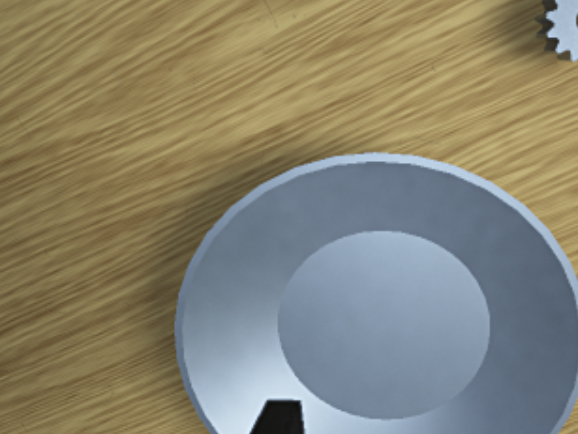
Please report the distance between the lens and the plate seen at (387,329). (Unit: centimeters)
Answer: about 22.1 cm
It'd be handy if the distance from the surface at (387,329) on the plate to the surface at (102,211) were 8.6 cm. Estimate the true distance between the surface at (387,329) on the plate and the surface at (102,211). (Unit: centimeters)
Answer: about 12.6 cm
